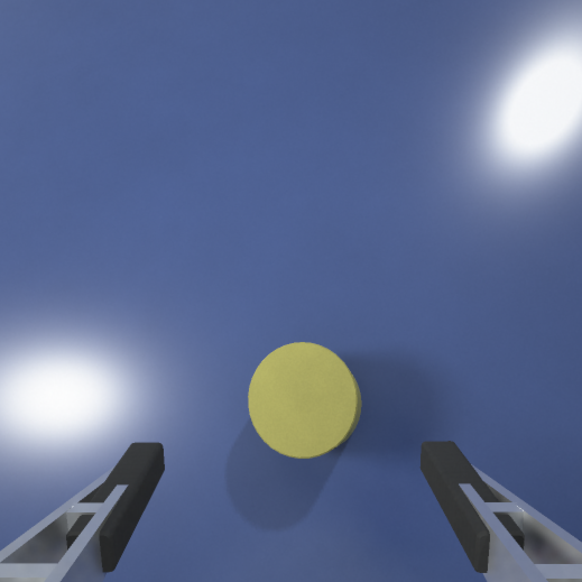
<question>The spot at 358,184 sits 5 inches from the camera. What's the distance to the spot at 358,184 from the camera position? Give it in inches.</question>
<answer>Using the given value, 5 inches.</answer>
